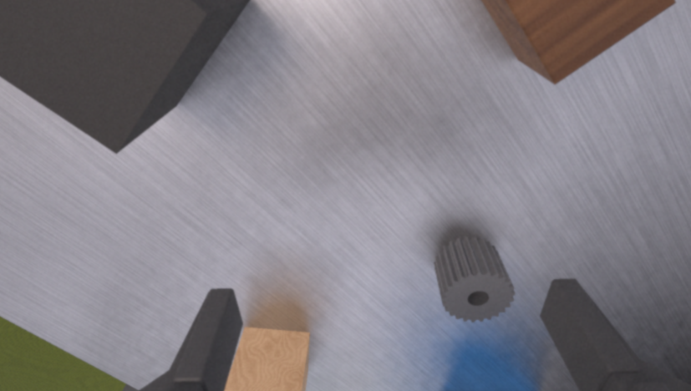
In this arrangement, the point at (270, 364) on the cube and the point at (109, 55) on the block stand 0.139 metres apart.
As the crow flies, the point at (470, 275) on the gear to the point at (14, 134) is 0.17 metres.
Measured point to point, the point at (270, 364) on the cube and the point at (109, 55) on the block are 0.139 metres apart.
